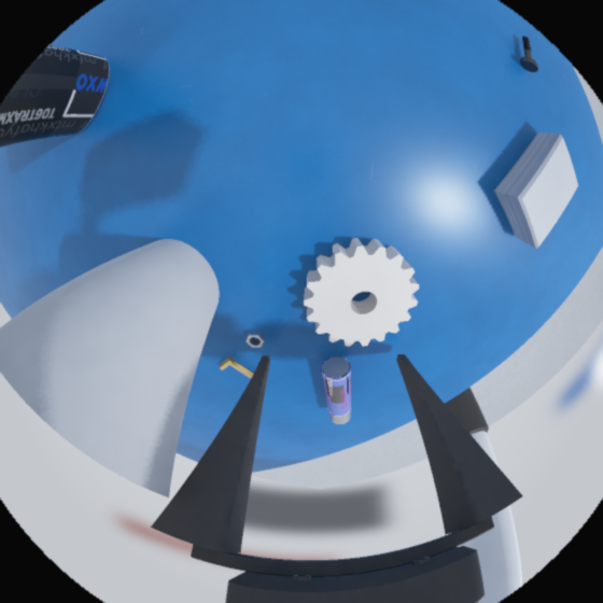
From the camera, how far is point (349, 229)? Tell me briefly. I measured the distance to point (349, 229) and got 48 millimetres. Point (349, 229) has a depth from the camera of 48 millimetres.
